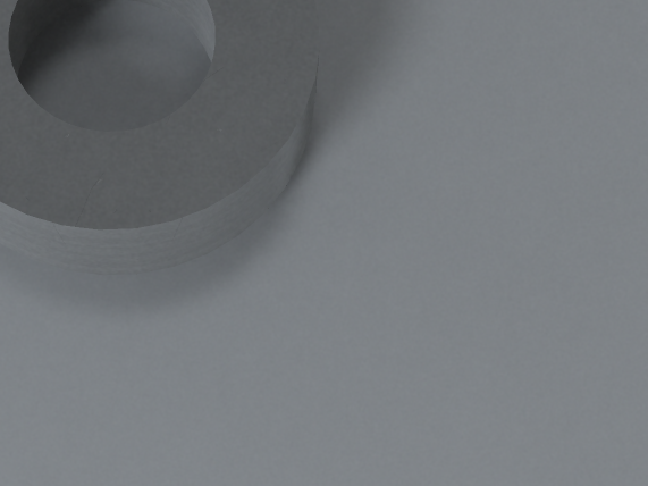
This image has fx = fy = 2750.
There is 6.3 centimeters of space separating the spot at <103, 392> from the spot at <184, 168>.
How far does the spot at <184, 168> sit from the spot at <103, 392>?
6.3 centimeters
